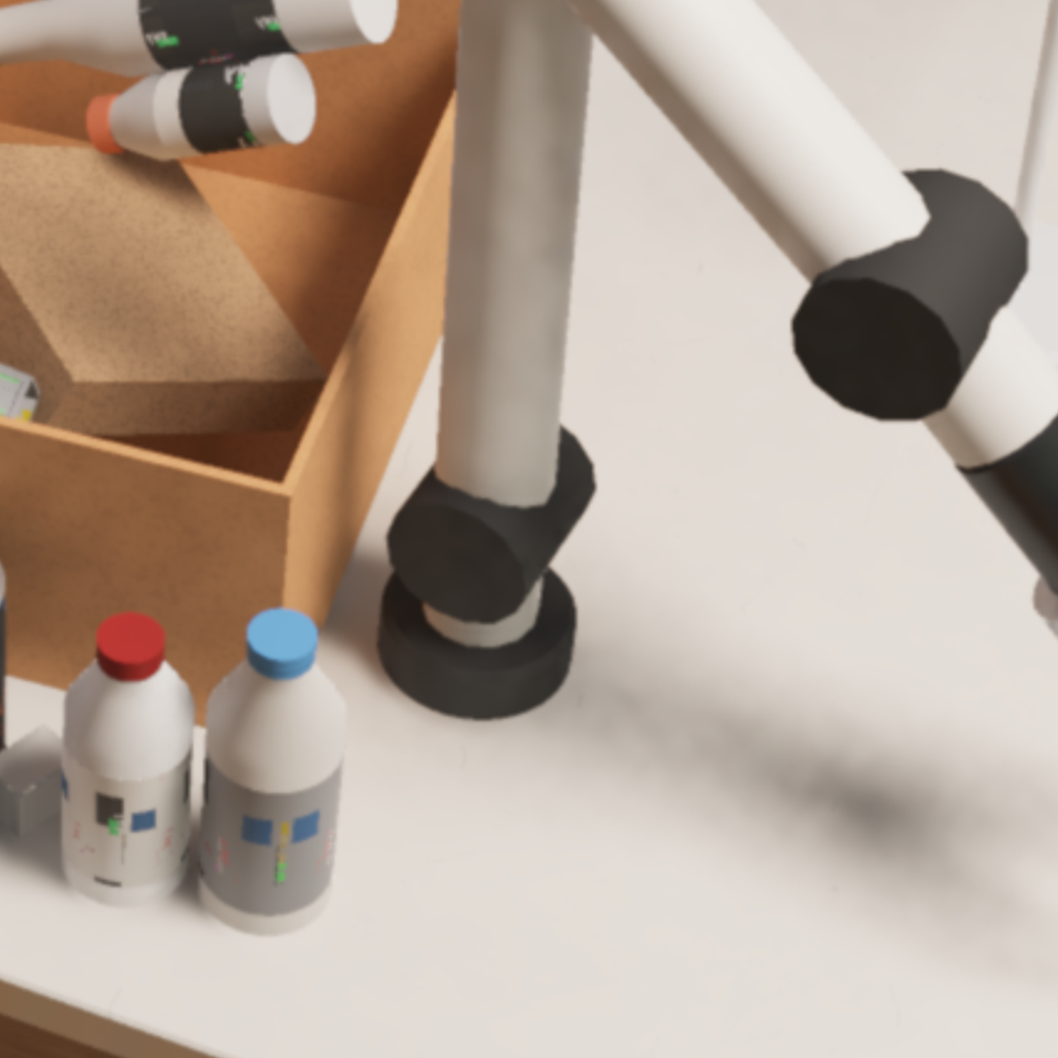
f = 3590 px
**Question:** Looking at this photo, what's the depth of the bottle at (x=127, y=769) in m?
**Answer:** roughly 1.58 metres

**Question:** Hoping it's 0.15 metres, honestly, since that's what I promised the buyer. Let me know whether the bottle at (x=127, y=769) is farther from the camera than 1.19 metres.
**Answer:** yes

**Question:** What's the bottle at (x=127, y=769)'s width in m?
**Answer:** roughly 0.06 metres

